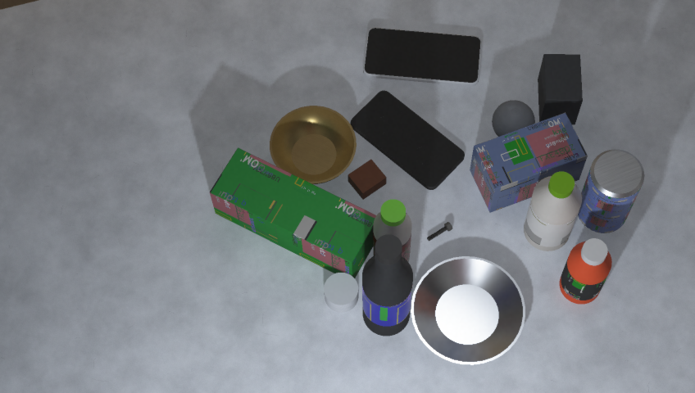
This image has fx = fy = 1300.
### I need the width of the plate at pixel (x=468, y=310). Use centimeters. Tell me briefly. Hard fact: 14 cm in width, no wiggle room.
14 cm, going by the figure you gave.

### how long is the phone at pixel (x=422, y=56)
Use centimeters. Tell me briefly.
16 cm end to end.

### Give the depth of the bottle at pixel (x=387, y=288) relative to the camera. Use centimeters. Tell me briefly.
Depth: 148 cm.

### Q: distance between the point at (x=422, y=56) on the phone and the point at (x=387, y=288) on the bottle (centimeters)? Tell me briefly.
It comes to 42 cm.

